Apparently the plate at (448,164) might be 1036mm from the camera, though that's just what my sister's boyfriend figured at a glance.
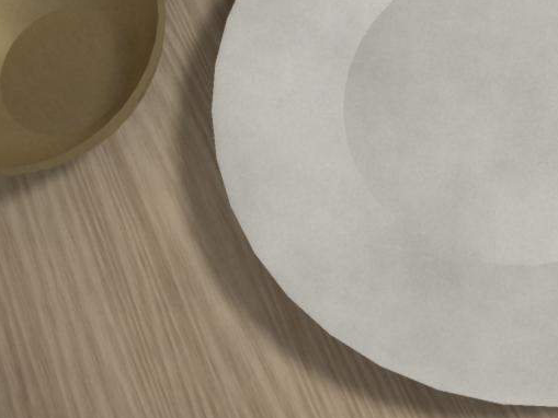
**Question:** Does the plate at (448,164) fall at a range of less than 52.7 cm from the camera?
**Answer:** Yes.

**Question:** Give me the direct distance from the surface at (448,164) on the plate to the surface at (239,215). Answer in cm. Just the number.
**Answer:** 8

